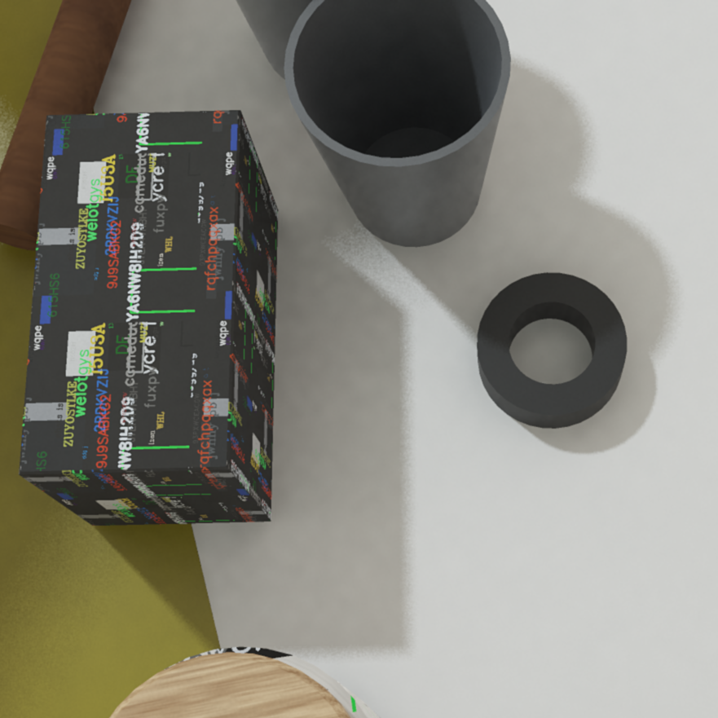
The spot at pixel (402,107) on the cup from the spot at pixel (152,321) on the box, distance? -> 15 cm
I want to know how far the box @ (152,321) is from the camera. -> 45.9 cm
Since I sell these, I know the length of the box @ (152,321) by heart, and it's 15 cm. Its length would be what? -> 15 cm
